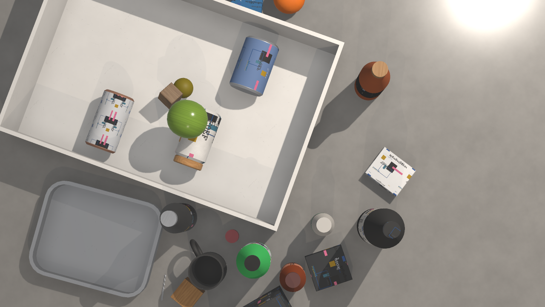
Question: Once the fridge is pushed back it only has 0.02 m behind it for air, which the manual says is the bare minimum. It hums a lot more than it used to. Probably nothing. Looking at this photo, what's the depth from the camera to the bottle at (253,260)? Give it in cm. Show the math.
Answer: Actual span ≈ 6.5 cm
Opposite edges: (239, 252), (269, 267)
Span in the image = sqrt((269 - 239)^2 + (267 - 252)^2) = 34 px
Focal length ≈ 870 px
Depth = focal length * actual span / span in the image = 870 * 6.5 / 34 = 166.3 cm
